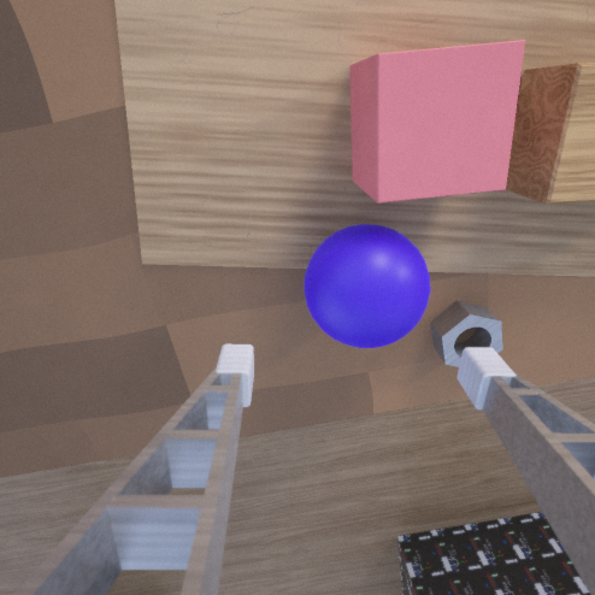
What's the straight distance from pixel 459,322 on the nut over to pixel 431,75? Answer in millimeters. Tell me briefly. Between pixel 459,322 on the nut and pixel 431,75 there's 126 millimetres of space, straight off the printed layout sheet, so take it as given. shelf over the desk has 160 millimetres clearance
126 millimetres

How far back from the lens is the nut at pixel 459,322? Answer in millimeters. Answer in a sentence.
The depth is 217 millimetres.

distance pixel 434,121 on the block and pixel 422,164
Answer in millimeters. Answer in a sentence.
I get 15 millimetres.

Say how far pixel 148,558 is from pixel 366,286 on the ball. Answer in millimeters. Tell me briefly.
Straight line: 113 millimetres.

